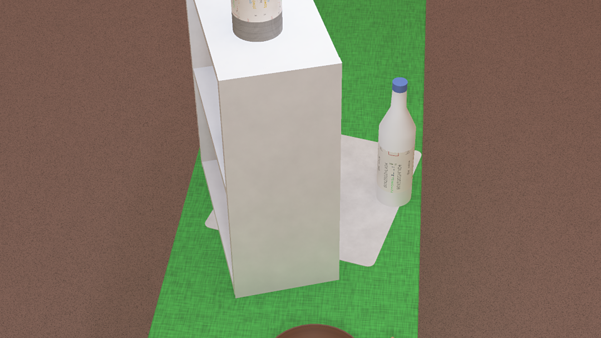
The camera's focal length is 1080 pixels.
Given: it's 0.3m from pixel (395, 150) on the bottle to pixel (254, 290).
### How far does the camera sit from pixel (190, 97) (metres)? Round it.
2.8m

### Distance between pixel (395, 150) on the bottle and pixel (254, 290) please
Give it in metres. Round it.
0.3m

